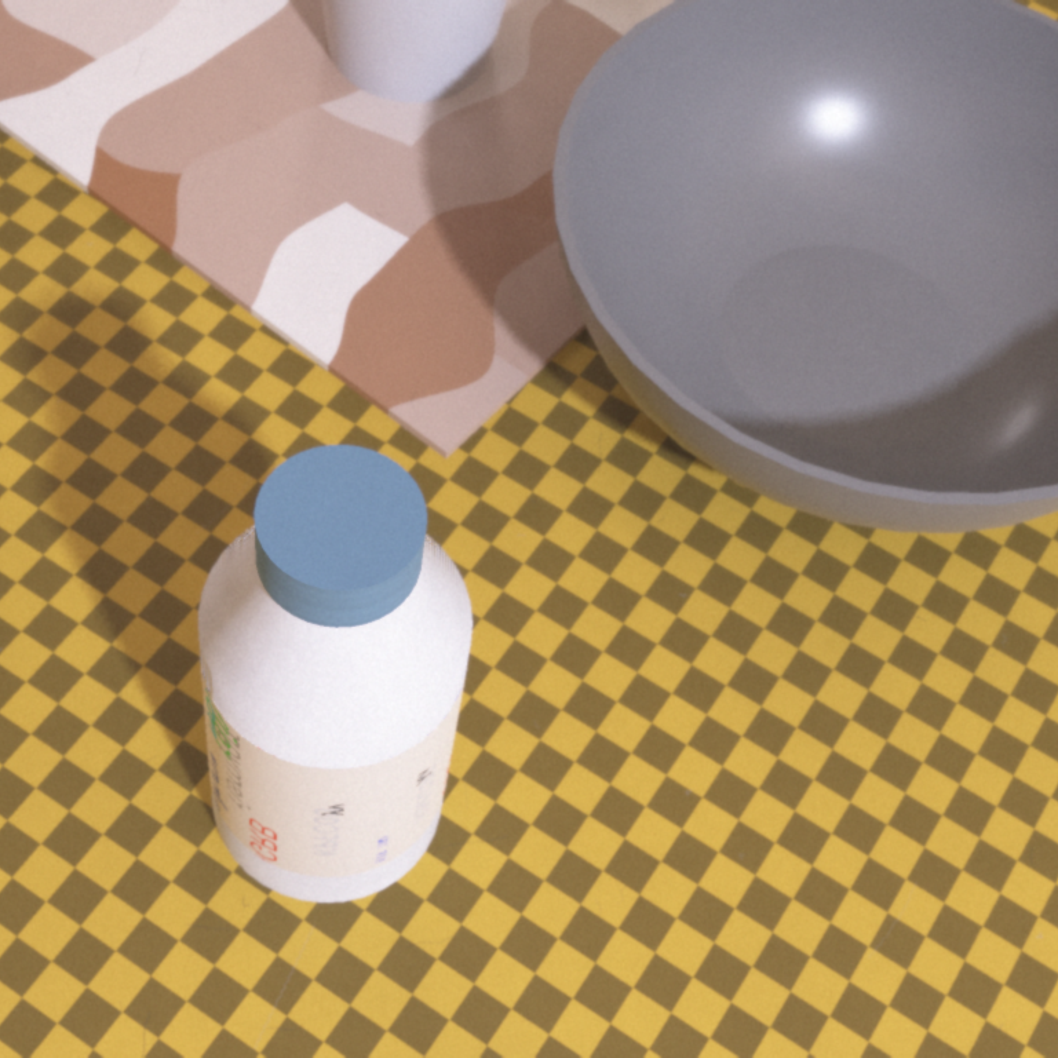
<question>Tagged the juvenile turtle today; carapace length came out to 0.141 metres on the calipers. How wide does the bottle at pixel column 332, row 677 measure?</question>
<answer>0.049 metres</answer>
